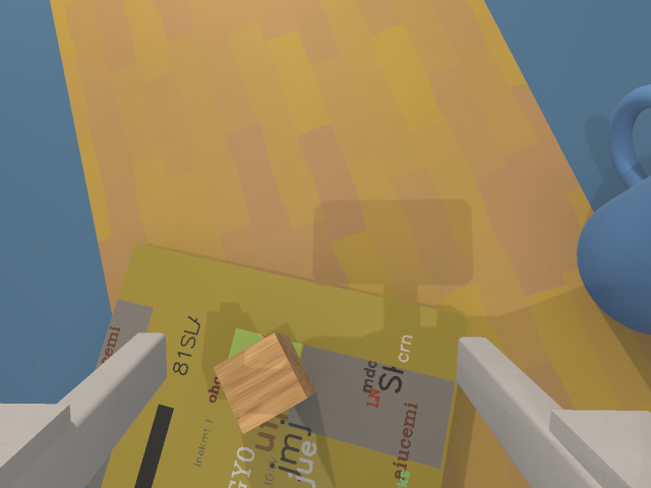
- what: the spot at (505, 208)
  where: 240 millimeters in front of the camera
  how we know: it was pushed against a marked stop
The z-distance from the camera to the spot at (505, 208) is 240 millimeters.
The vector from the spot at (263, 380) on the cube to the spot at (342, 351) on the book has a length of 46 millimeters.
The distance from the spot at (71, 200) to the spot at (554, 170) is 285 millimeters.
